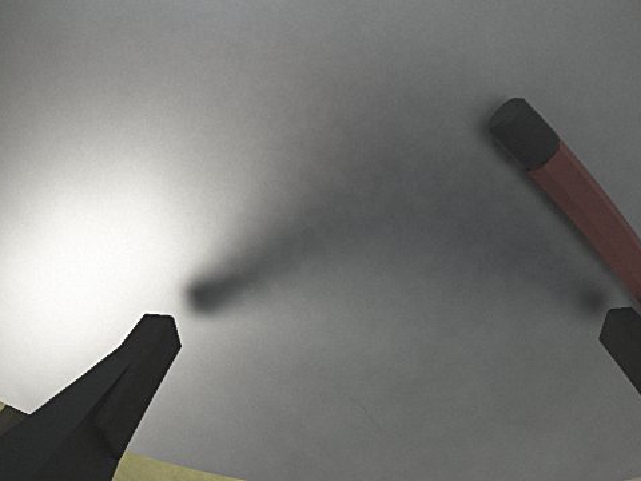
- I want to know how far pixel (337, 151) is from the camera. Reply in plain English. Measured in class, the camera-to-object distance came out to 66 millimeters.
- Pixel (337, 151) sits 66 millimeters from the camera.
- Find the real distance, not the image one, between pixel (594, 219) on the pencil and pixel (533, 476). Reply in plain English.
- The 3D distance between pixel (594, 219) on the pencil and pixel (533, 476) comes to 83 millimeters.
